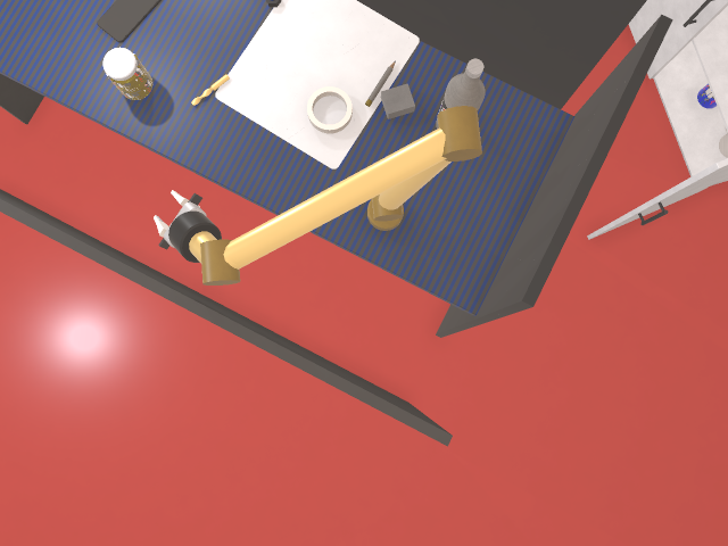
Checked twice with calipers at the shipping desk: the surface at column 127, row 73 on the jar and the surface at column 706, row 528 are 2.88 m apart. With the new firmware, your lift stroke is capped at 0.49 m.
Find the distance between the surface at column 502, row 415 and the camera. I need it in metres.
3.03
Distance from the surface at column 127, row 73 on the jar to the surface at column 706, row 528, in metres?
2.88
